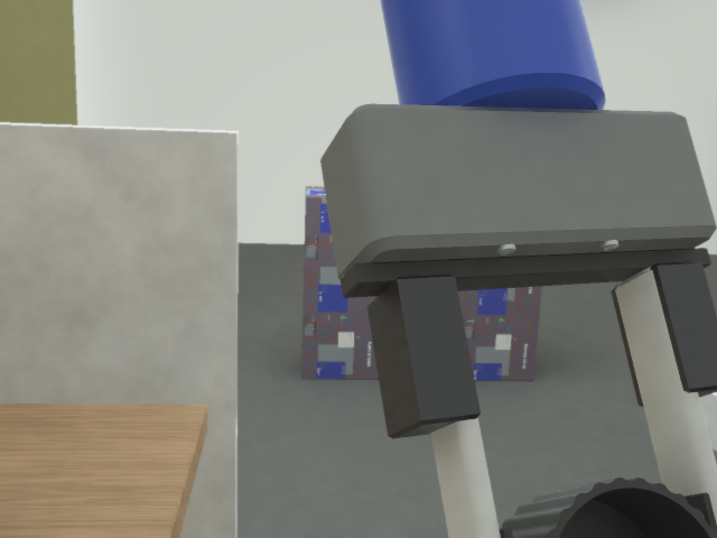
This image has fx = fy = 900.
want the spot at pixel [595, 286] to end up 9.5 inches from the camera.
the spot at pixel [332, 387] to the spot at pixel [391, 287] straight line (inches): 109.5
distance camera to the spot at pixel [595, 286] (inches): 174.8
